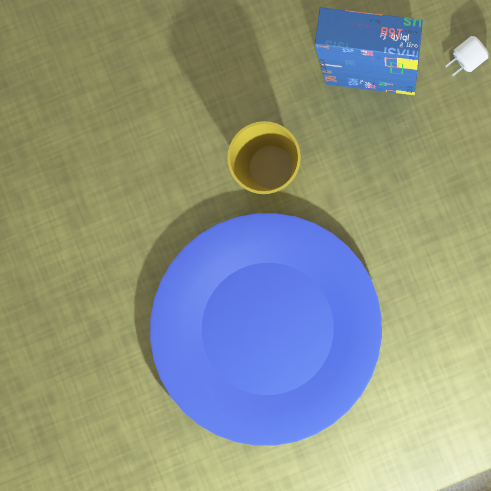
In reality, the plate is 25.7 cm wide.
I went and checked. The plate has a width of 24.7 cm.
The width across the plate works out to 24.7 cm.
